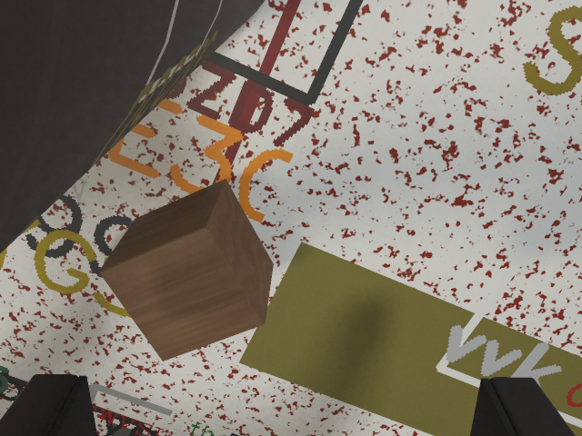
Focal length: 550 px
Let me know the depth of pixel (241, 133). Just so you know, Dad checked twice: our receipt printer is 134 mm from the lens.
146 mm

